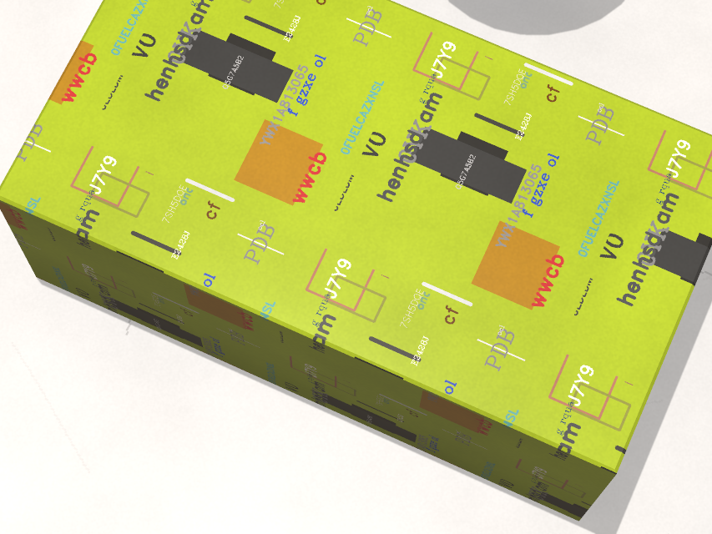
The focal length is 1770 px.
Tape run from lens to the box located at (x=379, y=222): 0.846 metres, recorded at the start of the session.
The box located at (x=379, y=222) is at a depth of 0.846 metres.
